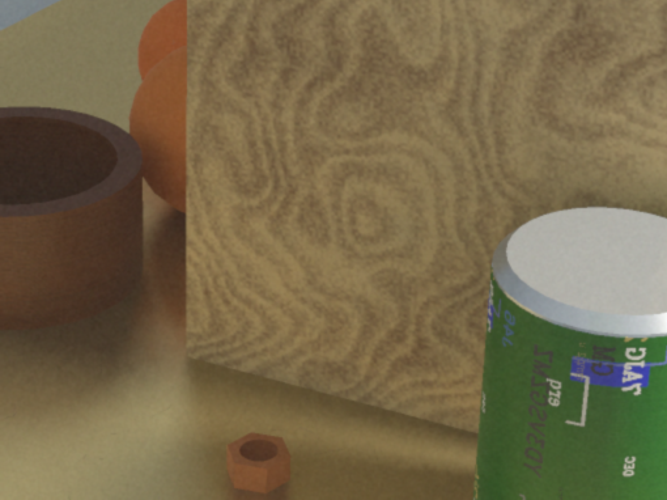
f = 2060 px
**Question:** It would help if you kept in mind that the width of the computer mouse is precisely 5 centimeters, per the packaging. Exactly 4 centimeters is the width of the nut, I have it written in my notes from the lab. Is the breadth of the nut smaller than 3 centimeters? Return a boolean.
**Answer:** false

